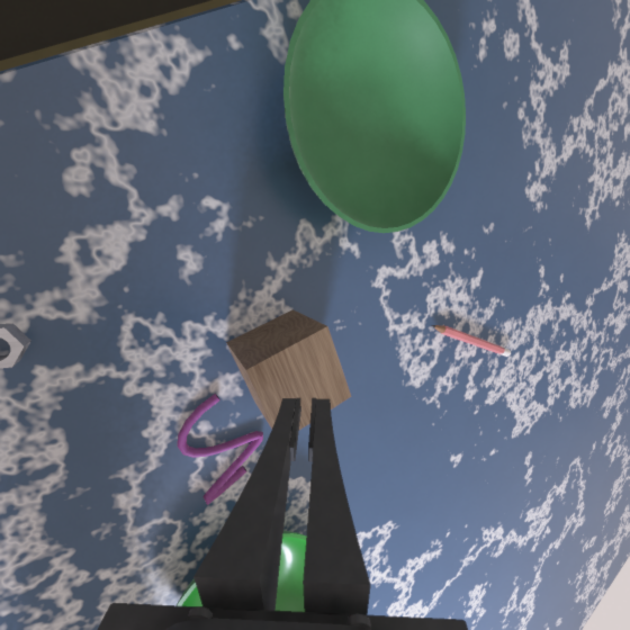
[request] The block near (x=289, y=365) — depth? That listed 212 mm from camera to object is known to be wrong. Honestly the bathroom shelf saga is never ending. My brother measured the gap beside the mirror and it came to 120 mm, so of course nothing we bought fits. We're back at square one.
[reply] The depth of the block near (x=289, y=365) is 167 mm.
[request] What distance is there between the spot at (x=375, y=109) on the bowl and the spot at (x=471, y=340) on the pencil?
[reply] The distance from the spot at (x=375, y=109) on the bowl to the spot at (x=471, y=340) on the pencil is 223 mm.
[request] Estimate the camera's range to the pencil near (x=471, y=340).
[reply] The camera is separated from the pencil near (x=471, y=340) by 305 mm.
